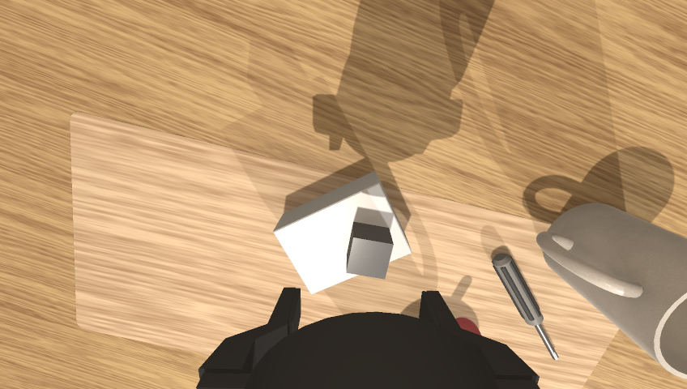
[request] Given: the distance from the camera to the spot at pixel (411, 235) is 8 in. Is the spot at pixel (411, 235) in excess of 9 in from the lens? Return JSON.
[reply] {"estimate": false}
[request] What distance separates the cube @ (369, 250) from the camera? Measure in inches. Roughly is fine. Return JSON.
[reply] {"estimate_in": 6}
